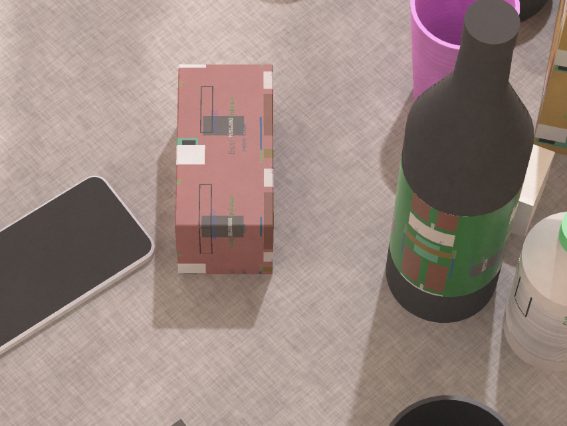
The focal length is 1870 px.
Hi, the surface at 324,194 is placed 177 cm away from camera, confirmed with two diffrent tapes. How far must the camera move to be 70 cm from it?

107 cm

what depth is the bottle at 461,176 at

around 148 cm

